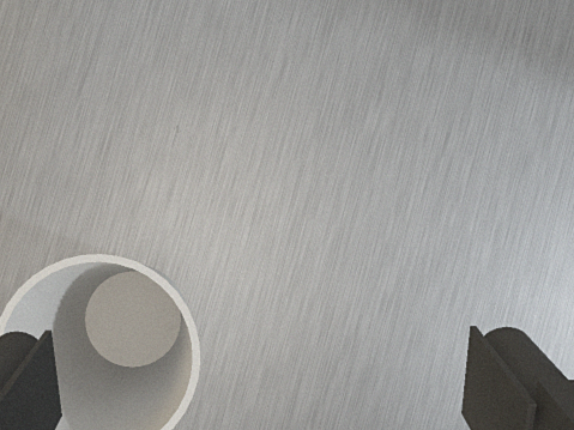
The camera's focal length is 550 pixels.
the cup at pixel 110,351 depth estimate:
0.288 meters
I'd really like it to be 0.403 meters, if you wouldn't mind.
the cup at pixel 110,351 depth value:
0.288 meters
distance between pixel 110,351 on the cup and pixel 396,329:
0.152 meters
